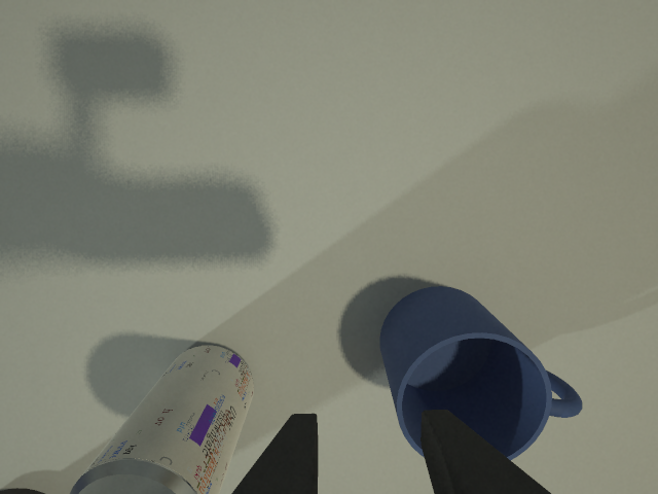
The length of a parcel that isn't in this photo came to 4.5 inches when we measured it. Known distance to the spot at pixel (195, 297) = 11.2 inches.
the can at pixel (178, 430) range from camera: 7.9 inches
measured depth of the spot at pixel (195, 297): 11.2 inches
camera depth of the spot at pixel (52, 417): 12.1 inches
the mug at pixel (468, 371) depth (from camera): 11.4 inches
